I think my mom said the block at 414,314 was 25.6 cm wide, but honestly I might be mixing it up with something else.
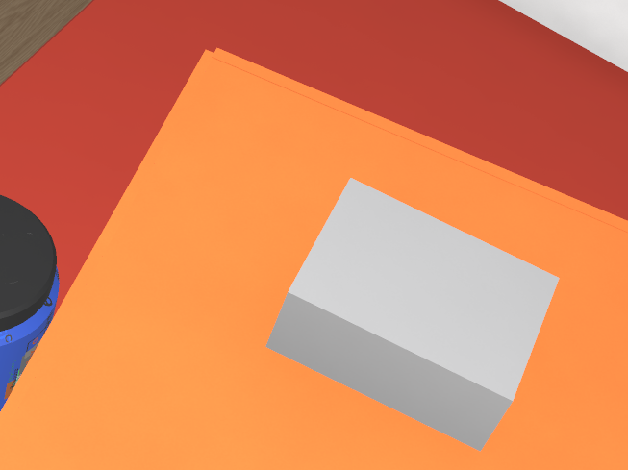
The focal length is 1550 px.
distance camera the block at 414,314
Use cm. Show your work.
Real size ≈ 7.7 cm
Opposite edges: (304, 261), (524, 367)
Apparent size = √((524 − 304)² + (367 − 261)²) = 244 px
Distance = focal length × real size / apparent size = 1550 × 7.7 / 244 = 48.9 cm
